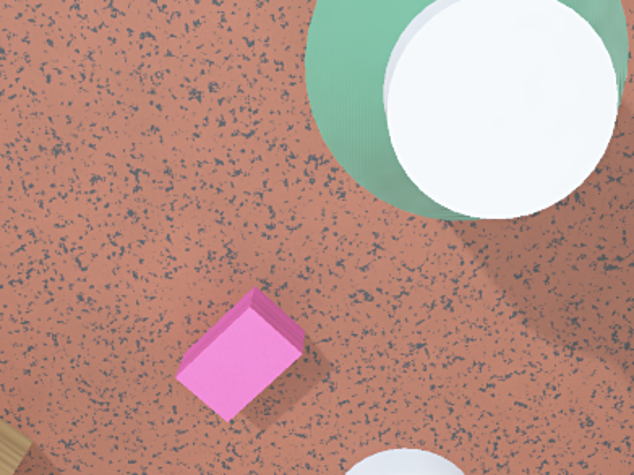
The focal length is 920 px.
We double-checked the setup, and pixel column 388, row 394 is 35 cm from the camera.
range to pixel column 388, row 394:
35 cm
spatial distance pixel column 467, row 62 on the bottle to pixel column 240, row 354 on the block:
19.4 cm
